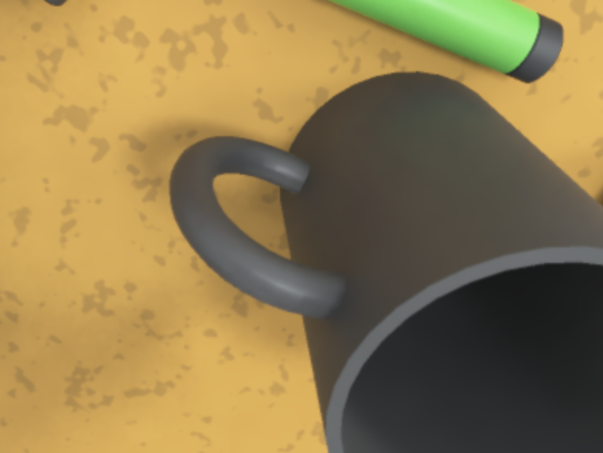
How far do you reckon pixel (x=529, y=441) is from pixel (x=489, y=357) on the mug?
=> ~31 millimetres.
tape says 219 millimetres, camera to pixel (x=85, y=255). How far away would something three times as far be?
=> 657 millimetres.
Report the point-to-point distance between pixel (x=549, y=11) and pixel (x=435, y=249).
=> ~113 millimetres.
